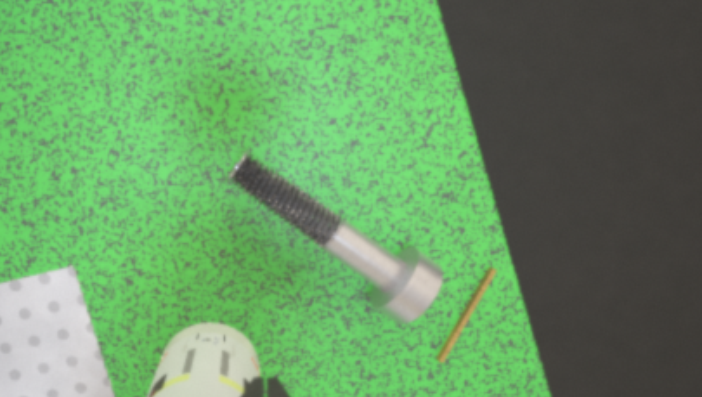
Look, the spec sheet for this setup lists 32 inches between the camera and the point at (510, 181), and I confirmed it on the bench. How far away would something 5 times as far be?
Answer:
160 inches.
